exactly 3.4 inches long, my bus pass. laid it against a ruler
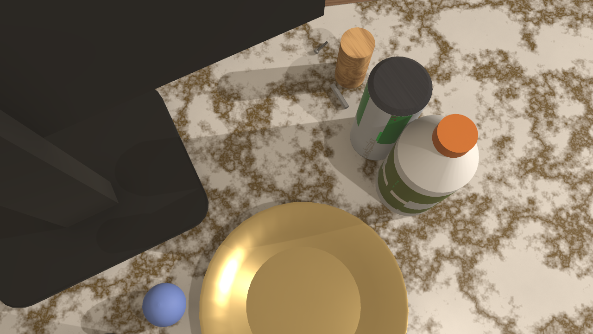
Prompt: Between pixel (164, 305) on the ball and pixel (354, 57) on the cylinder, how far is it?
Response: It comes to 11.5 inches.

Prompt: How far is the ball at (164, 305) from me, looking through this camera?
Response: Looks like 17 inches.

